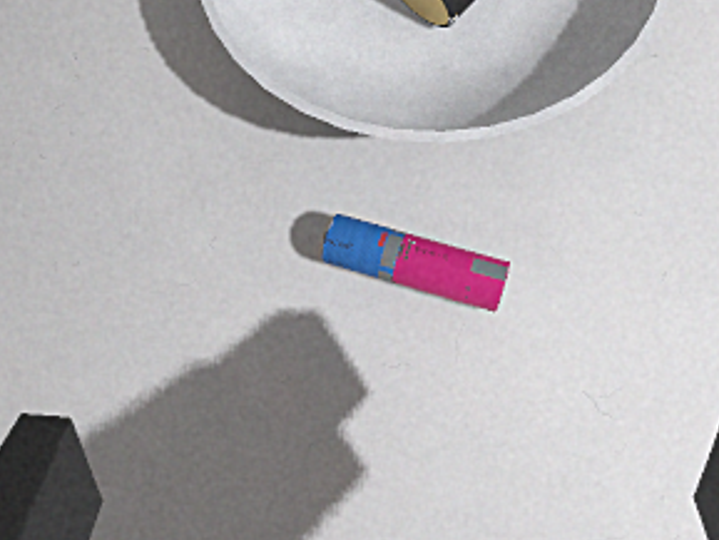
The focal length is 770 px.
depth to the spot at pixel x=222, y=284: 22.3 centimeters
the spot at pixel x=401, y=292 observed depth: 21.6 centimeters
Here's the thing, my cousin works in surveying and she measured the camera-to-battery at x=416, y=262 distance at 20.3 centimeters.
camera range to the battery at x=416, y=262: 20.3 centimeters
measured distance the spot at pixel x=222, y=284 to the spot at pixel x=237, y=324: 1.3 centimeters
